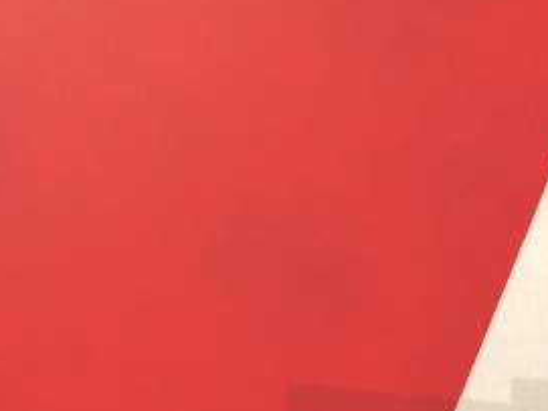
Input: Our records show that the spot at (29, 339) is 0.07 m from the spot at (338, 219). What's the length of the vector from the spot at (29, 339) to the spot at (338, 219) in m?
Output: 0.07 m.
